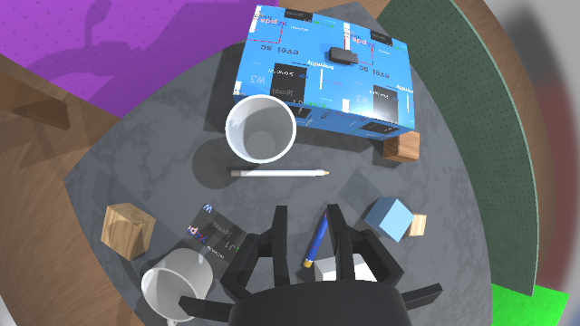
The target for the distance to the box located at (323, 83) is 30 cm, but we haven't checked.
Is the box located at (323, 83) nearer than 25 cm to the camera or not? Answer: Yes.
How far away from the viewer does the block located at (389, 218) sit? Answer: 25.6 cm.
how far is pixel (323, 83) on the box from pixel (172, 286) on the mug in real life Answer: 34.7 cm.
